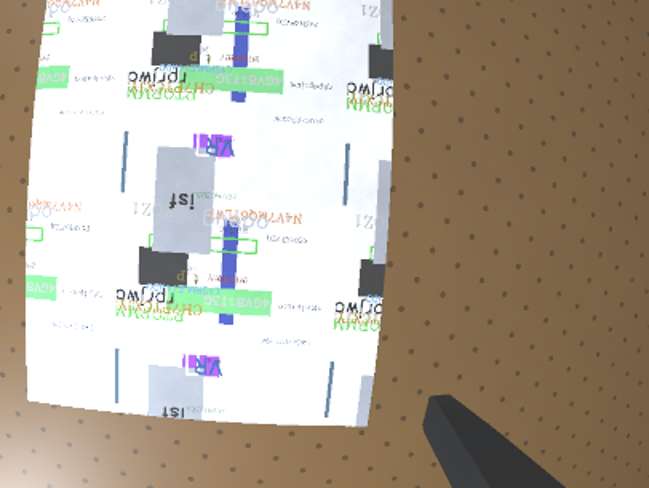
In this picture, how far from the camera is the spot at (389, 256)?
29.2cm
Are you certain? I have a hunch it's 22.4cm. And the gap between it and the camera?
29.2cm
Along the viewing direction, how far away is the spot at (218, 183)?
27.3cm
